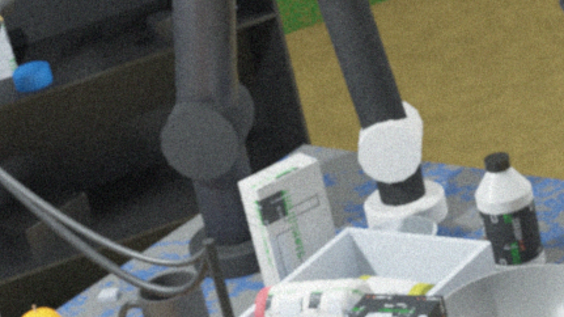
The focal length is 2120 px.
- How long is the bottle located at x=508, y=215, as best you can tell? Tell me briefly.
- 0.14 metres.
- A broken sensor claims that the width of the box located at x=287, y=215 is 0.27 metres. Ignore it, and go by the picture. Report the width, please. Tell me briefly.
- 0.1 metres
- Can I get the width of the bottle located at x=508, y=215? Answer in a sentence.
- I'd say 0.06 metres.
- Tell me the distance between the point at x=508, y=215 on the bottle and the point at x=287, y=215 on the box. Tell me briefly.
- 0.26 metres or so.
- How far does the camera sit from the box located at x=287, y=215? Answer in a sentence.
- The box located at x=287, y=215 sits about 2.53 metres away.
